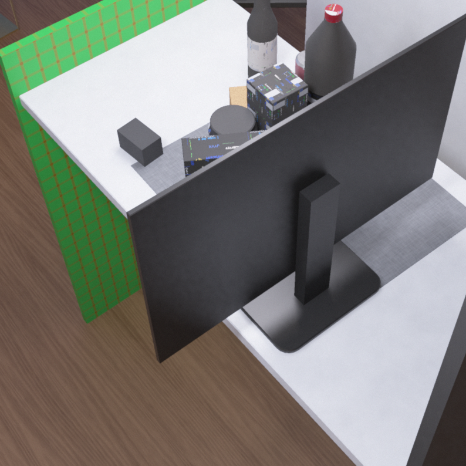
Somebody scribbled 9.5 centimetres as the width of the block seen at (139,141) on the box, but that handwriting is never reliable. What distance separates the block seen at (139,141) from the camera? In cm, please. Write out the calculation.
Actual size ≈ 6.1 cm
Endpoints: (130, 154), (150, 129)
Size in the image = √((150 − 130)² + (154 − 129)²) = 32 px
Focal length ≈ 830 px
Depth = focal length × actual size ÷ size in the image = 830 × 6.1 ÷ 32 = 158.2 cm
